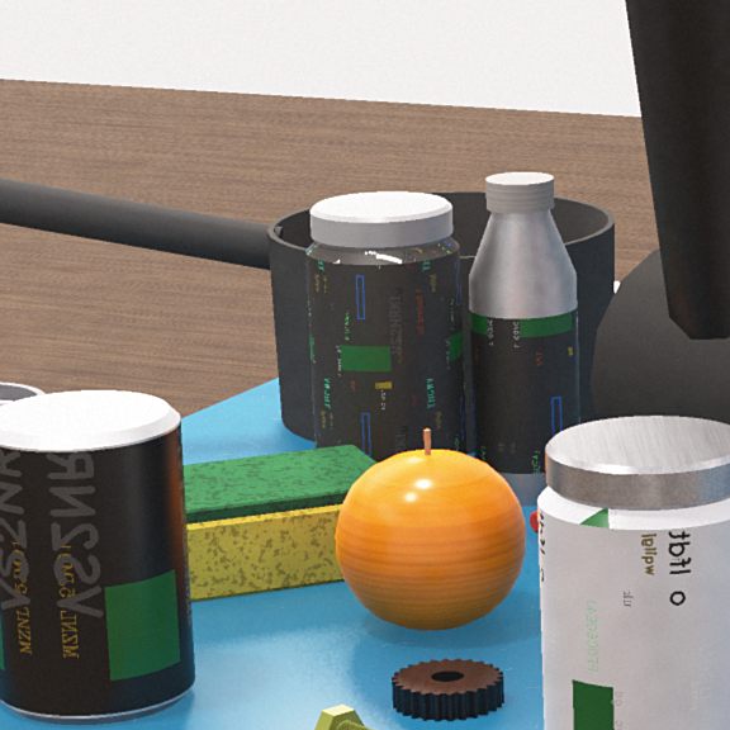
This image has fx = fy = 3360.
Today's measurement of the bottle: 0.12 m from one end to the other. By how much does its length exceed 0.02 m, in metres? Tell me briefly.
That would be 0.1 m.
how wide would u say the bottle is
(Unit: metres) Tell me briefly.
0.04 m wide.
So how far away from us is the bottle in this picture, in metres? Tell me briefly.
The camera is 1.2 m from the bottle.
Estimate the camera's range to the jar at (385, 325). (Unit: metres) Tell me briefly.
The depth is 1.18 m.
